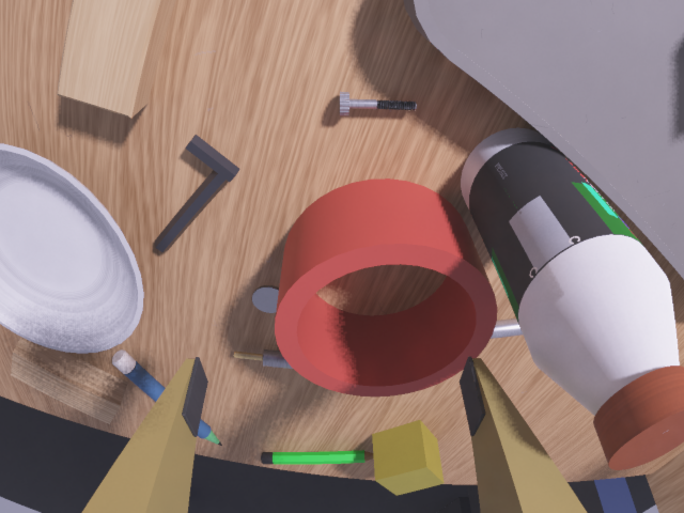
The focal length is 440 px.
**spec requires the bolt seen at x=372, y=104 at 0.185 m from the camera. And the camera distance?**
0.162 m

